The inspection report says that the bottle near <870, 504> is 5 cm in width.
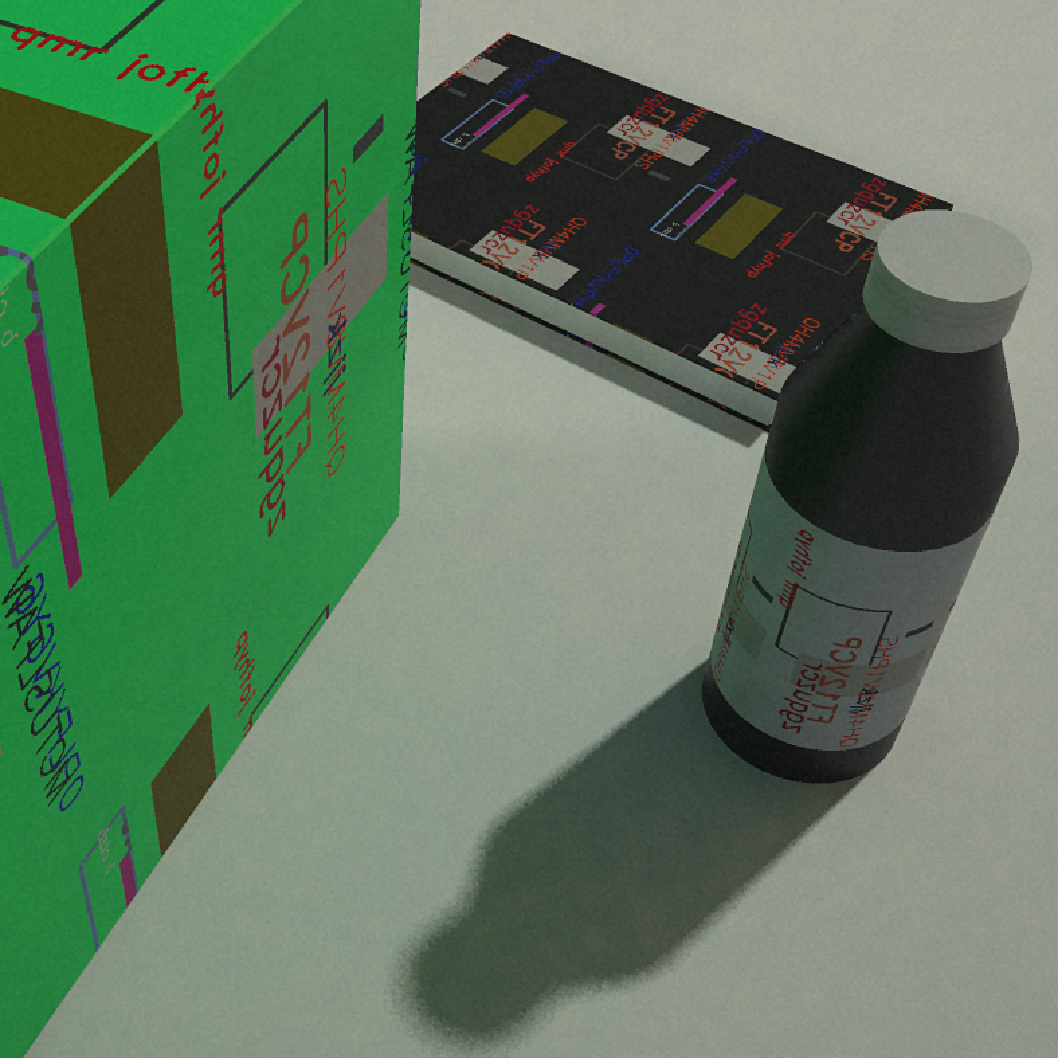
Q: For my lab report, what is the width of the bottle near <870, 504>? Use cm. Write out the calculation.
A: True span = 5.0 cm, as given
No estimate is needed, so the answer is 5.0 cm.
